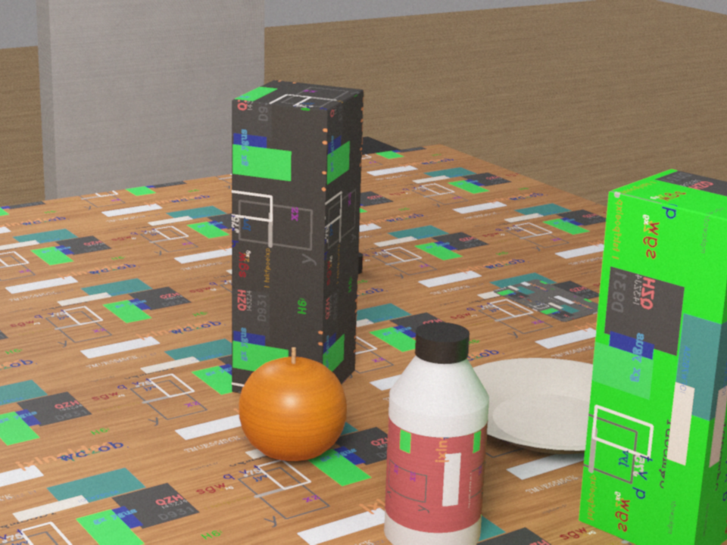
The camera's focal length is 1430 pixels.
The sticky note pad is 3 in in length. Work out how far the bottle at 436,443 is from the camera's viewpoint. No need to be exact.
31 in

